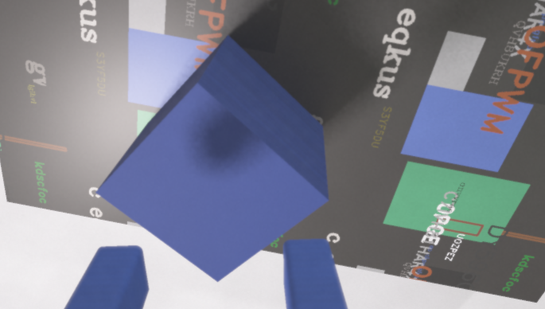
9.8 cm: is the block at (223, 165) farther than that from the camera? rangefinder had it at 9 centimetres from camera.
No.
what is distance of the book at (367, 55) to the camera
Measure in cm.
The depth is 11.4 cm.
